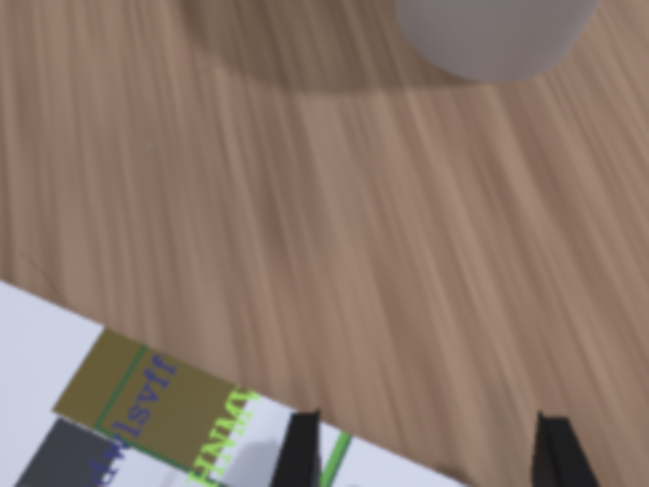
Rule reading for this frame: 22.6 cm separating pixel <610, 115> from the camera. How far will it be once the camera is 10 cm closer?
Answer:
12.6 cm
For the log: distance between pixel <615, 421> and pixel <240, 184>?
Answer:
roughly 10.7 cm
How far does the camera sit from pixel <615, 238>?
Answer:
roughly 20.8 cm
